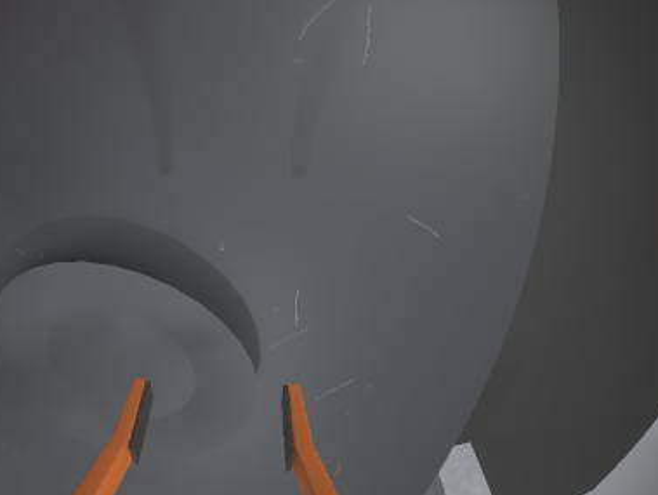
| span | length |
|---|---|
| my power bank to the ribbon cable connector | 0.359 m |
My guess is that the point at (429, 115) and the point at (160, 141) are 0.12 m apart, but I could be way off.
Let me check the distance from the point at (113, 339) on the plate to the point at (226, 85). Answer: approx. 0.151 m
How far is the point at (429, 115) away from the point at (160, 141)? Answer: approx. 0.121 m
